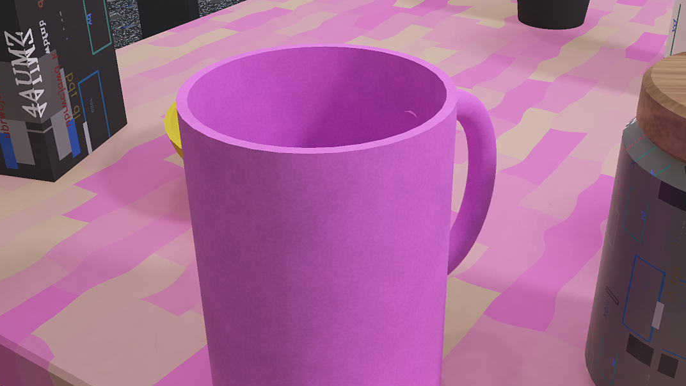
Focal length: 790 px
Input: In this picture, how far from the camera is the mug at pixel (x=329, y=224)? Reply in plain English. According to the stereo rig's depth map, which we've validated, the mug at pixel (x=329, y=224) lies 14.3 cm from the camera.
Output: The answer is 14.3 cm.
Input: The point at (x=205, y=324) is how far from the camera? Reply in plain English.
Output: The camera is 17.8 cm from the point at (x=205, y=324).
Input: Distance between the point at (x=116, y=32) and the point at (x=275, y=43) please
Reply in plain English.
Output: I get 193.1 cm.
